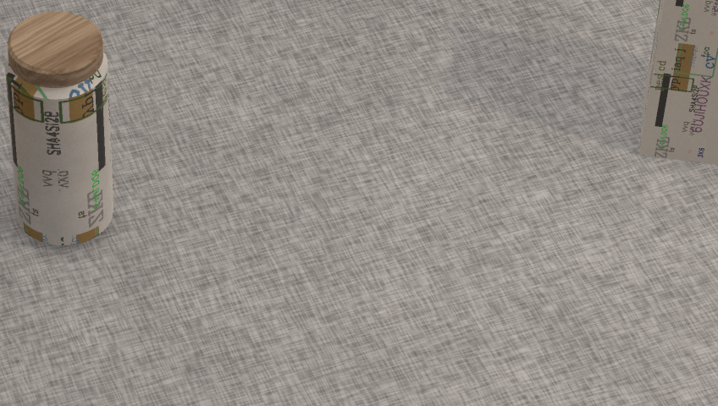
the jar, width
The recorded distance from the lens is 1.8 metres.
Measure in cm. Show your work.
Depth ≈ 180.0 cm (your figure)
Endpoints: (10, 130), (109, 126)
Size in pixels = √((109 - 10)² + (130 - 126)²) = 99 px
Focal length ≈ 2500 px
True size = depth × size in pixels / focal length = 180.0 × 99 / 2500 = 7.1 cm
